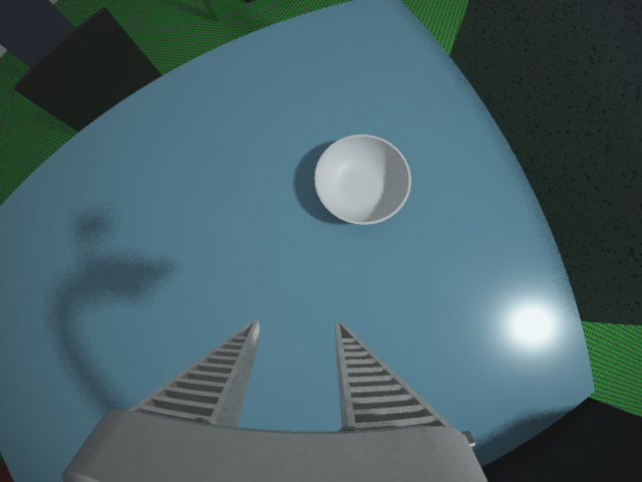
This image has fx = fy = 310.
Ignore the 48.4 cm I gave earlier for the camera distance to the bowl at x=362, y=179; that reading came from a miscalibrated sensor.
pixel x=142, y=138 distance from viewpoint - 48.5 cm
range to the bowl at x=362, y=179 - 42.6 cm
